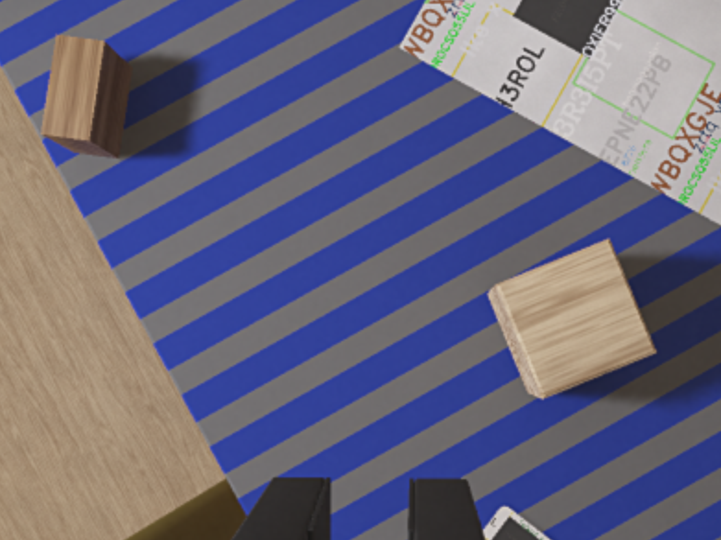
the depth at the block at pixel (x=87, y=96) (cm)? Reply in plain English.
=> Roughly 36.7 centimetres from the viewpoint.
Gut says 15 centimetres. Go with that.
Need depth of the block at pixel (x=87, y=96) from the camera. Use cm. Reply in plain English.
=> 36.7 centimetres or so.
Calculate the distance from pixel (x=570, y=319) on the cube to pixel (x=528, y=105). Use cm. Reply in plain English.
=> The distance is about 12.4 centimetres.
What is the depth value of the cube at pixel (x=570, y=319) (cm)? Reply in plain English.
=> Roughly 31.2 centimetres.
